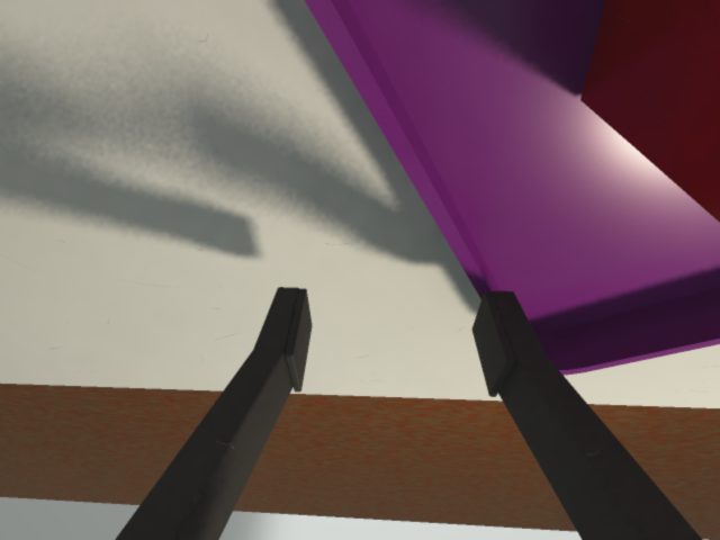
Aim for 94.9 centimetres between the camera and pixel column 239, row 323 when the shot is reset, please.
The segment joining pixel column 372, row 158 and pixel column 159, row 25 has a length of 6.7 centimetres.
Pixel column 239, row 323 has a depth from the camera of 18.1 centimetres.
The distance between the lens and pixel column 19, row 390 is 193.8 centimetres.
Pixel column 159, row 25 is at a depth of 9.1 centimetres.
